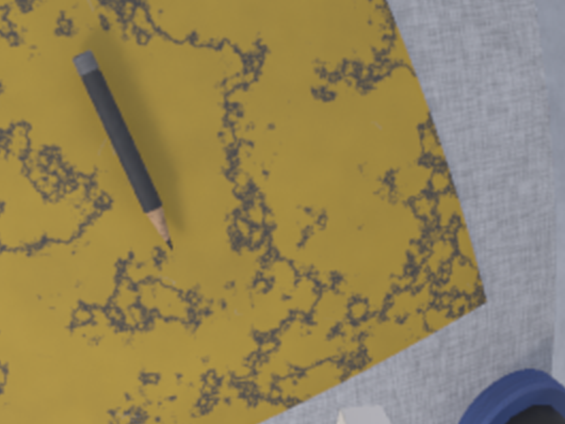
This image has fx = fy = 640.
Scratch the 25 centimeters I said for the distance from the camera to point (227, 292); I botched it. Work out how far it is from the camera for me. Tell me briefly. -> In camera coordinates, point (227, 292) has a depth of 31.8 centimeters.
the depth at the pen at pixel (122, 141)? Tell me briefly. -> The range from the camera to the pen at pixel (122, 141) is 27.7 centimeters.
